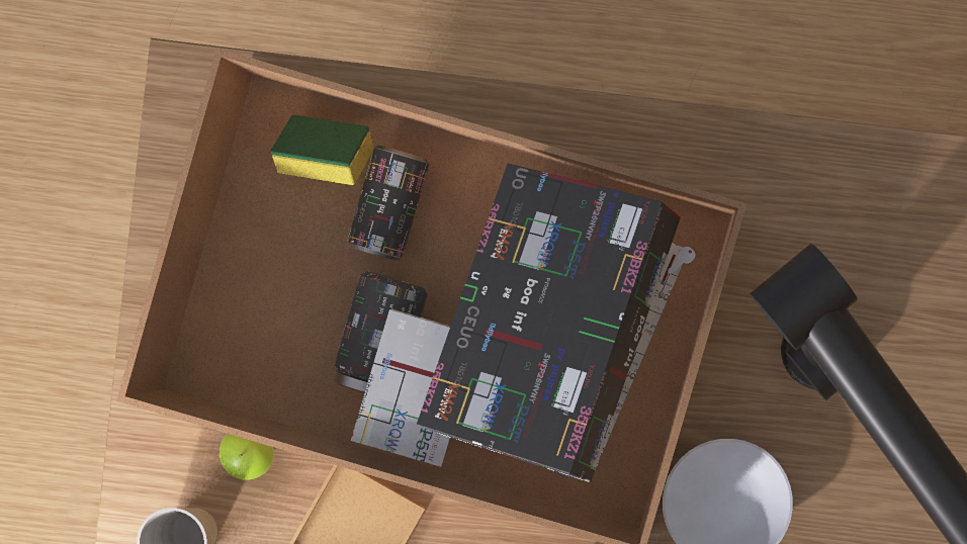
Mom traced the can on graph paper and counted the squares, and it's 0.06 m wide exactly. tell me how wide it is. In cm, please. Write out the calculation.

True size ≈ 6.0 cm (as stated)
There's nothing to calculate: the width is 6.0 cm.
